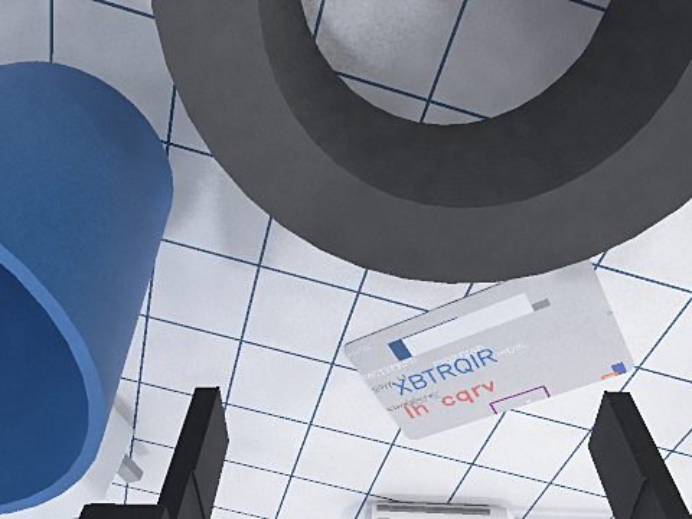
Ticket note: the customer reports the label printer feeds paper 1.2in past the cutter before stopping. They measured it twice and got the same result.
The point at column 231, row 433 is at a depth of 9.3in.
